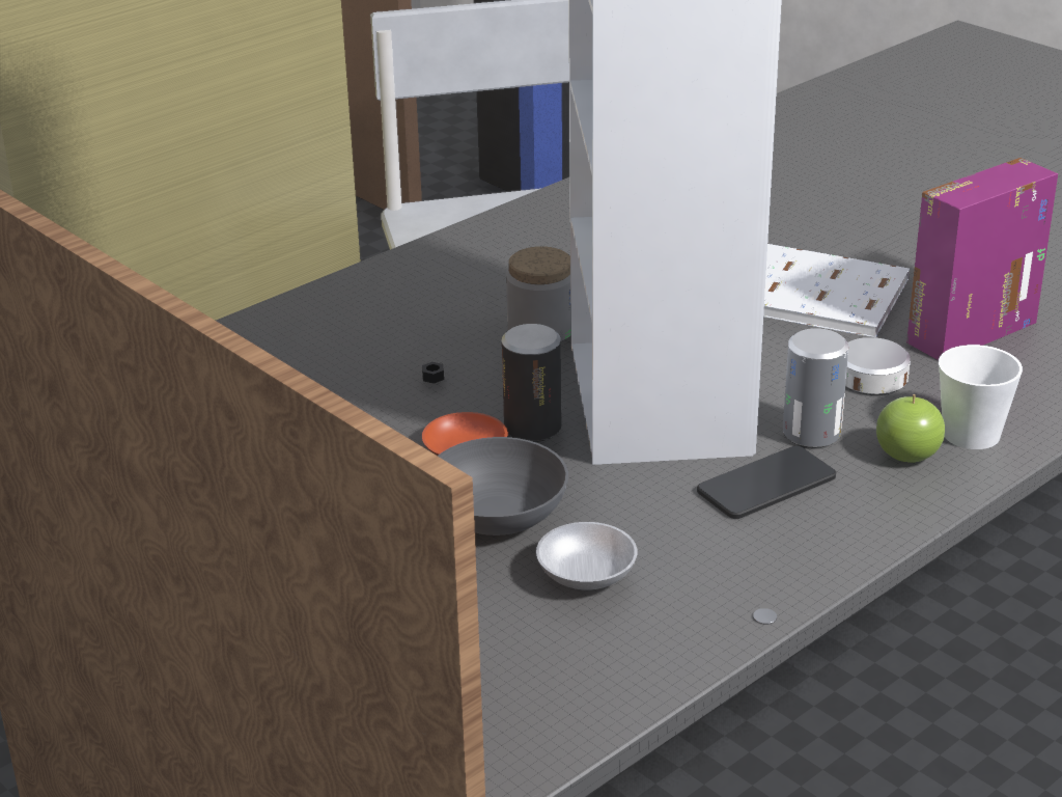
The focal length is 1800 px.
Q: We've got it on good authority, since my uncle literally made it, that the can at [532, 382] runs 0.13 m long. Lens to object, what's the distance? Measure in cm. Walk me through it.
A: Physical size = 13.0 cm (as stated)
Opposite edges: (531, 324), (531, 440)
Apparent size = 440 - 324 = 116 px
Distance = focal length × physical size / apparent size = 1800 × 13.0 / 116 = 201.7 cm
